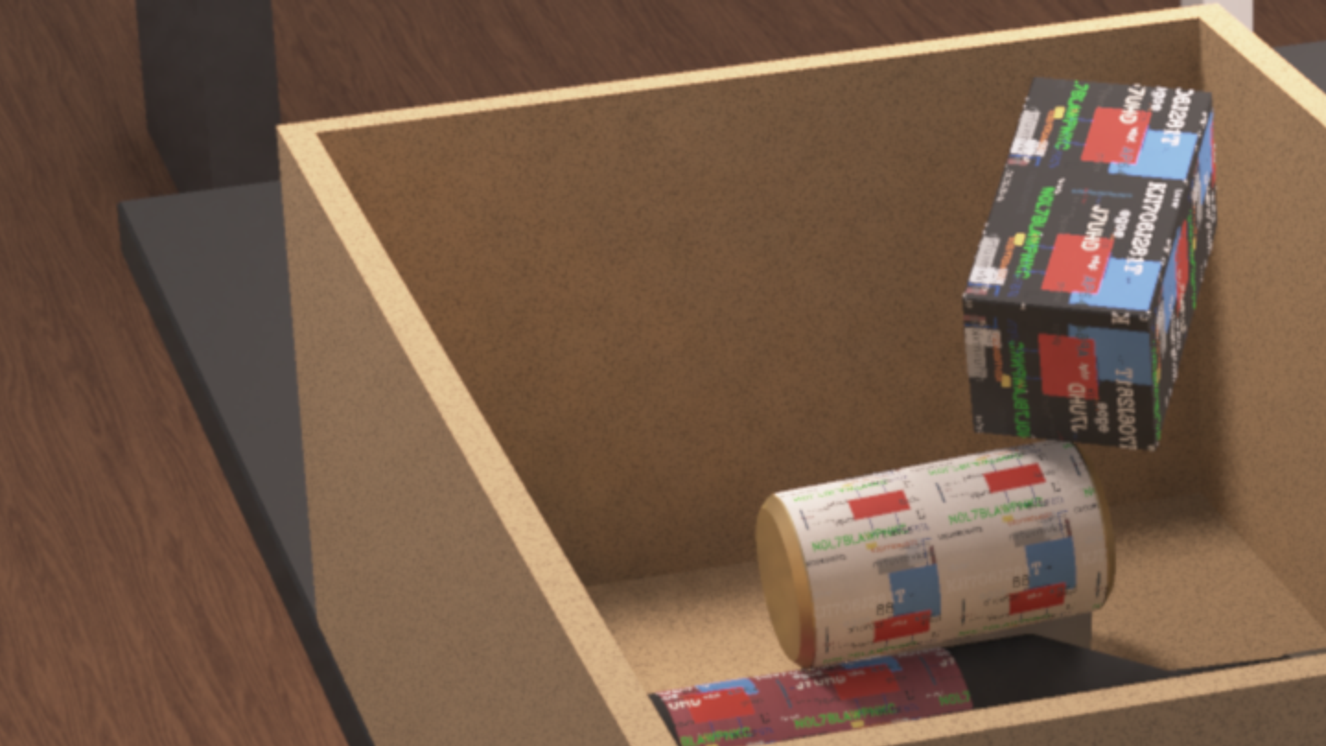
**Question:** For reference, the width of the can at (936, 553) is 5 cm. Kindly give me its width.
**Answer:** 5 cm wide.

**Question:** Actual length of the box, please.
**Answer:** 11 cm end to end.

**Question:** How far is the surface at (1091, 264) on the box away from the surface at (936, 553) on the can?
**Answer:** 9 cm

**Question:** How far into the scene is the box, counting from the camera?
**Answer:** That's 140 cm.

